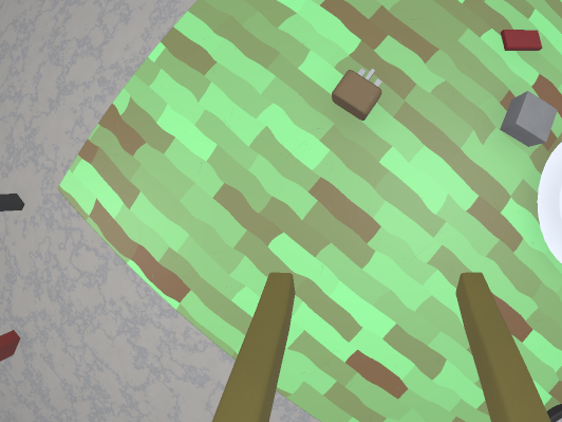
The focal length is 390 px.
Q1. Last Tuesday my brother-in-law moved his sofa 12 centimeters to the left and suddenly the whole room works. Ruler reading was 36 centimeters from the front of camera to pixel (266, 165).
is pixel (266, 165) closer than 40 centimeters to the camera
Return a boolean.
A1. True

